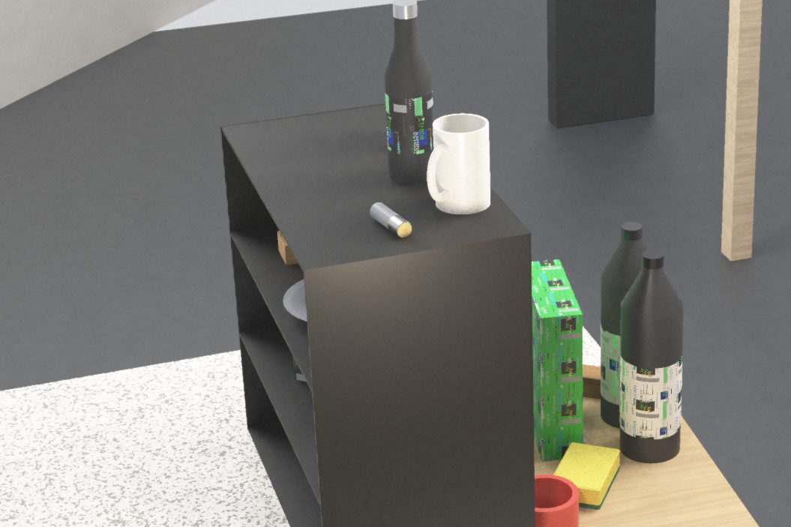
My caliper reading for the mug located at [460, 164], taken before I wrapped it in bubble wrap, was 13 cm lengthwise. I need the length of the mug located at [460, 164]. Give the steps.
Actual size = 13.0 cm (as stated)
There's nothing to calculate: the length is 13.0 cm.
